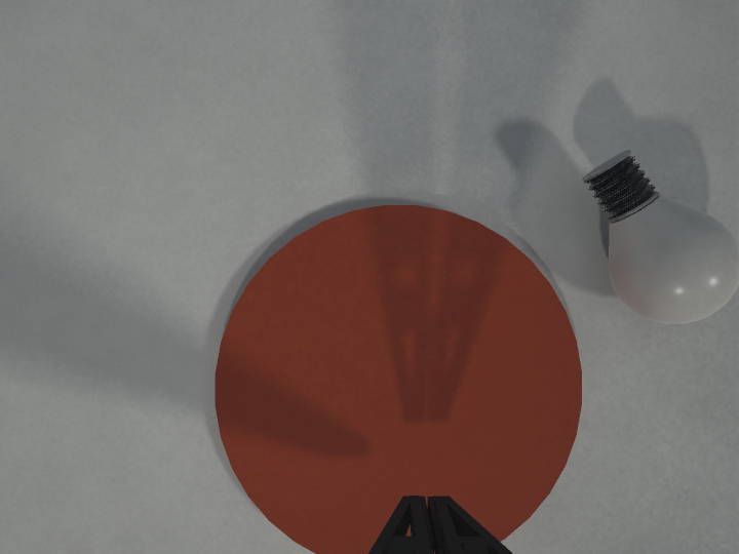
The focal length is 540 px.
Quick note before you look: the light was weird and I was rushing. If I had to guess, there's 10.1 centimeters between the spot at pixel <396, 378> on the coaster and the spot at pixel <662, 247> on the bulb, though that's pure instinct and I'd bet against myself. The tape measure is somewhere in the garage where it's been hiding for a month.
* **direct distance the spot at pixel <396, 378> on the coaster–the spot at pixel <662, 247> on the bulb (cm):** 7.5
